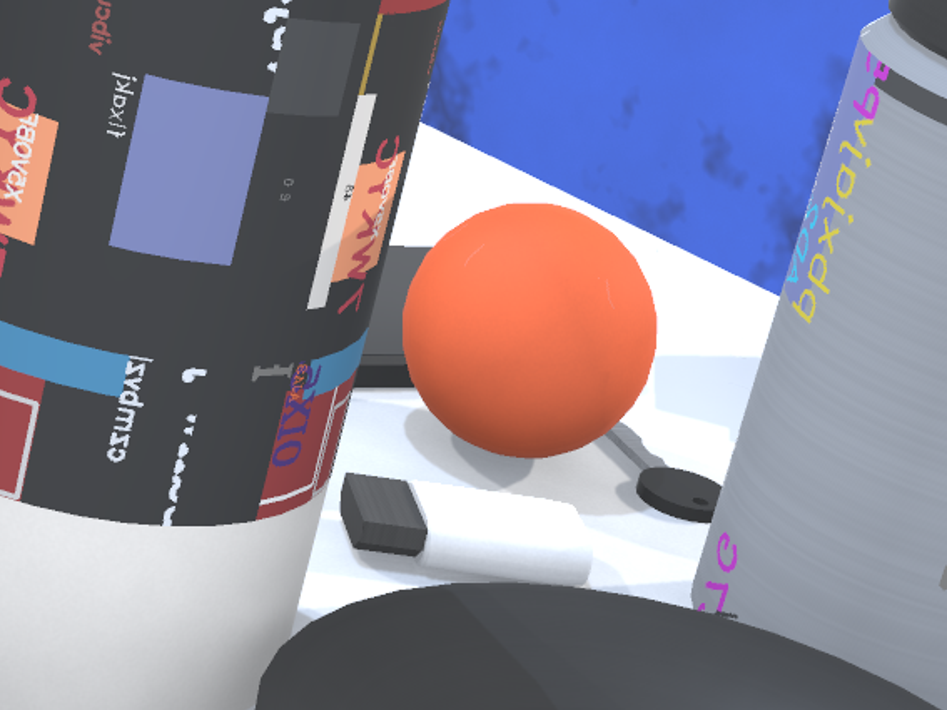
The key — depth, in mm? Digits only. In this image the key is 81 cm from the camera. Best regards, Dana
810
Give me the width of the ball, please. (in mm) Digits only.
67
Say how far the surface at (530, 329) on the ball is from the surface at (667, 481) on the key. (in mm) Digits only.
70
